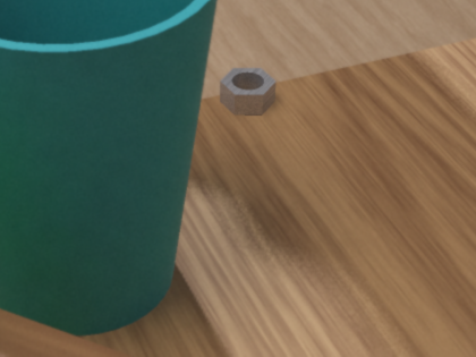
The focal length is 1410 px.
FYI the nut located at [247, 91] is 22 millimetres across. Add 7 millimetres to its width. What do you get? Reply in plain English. That would be 29 millimetres.
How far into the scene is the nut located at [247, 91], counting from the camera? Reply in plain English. That's 572 millimetres.
